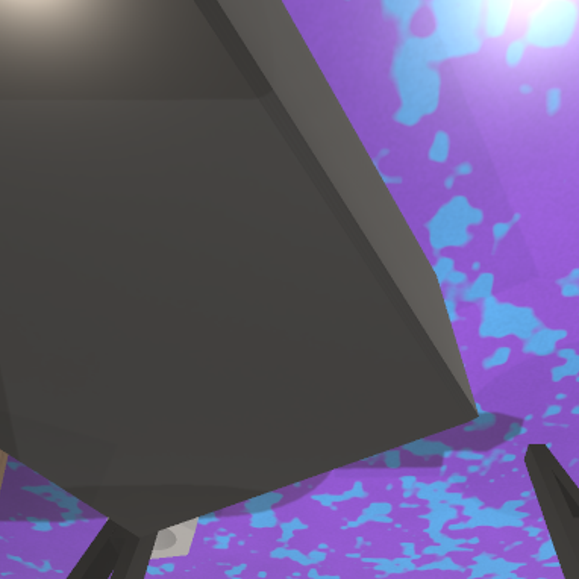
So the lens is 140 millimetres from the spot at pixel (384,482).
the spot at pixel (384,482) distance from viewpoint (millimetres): 140
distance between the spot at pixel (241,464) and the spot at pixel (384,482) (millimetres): 82
